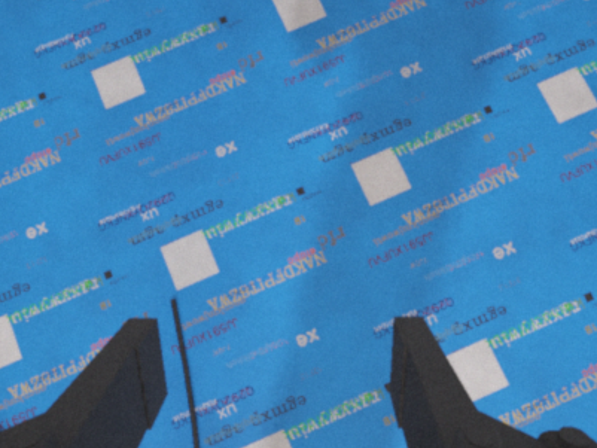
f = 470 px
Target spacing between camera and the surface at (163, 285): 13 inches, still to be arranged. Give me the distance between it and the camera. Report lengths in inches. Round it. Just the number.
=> 15
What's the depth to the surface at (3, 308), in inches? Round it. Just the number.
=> 16
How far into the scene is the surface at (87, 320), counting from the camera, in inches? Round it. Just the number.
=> 15
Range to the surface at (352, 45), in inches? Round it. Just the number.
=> 17
